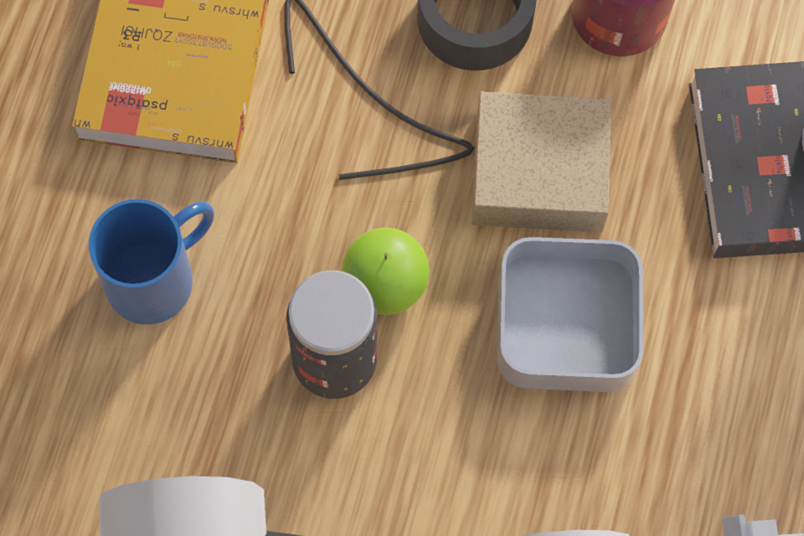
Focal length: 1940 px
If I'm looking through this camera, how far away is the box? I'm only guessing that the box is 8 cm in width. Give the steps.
True size ≈ 11.1 cm
Endpoints: (475, 158), (609, 165)
Size in the image = √((609 - 475)² + (165 - 158)²) = 134 px
Depth = focal length × true size / size in the image = 1940 × 11.1 / 134 = 160.7 cm
